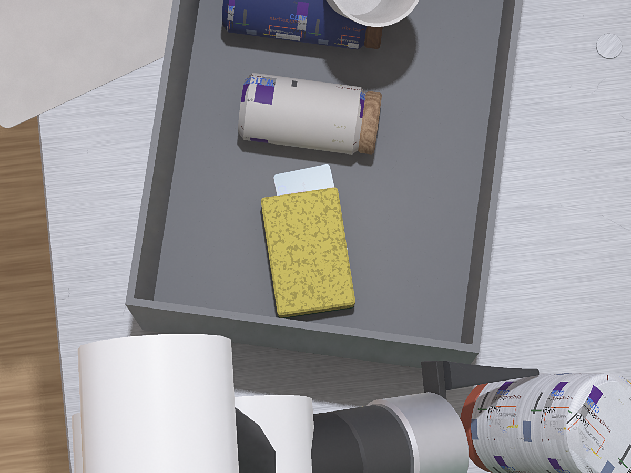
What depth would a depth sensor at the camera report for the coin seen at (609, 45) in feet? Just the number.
6.1
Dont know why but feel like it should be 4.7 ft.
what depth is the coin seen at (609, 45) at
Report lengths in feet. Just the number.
6.1
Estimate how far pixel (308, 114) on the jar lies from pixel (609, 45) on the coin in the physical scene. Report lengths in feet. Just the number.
1
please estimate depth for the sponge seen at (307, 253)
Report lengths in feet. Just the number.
5.8
